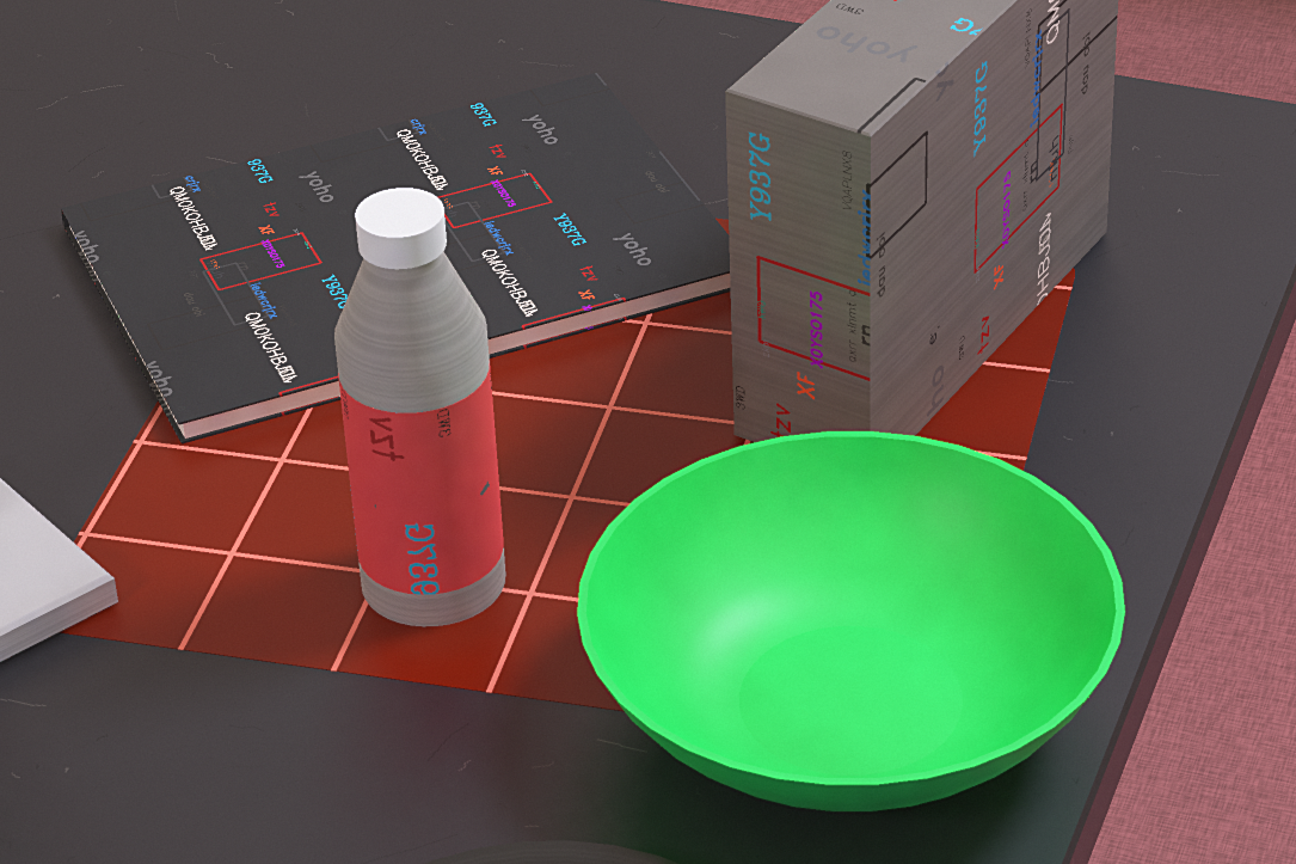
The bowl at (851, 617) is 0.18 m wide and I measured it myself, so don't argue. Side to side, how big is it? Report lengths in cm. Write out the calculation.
Actual size = 18.0 cm (from the question)
There's nothing to calculate: the width is 18.0 cm.
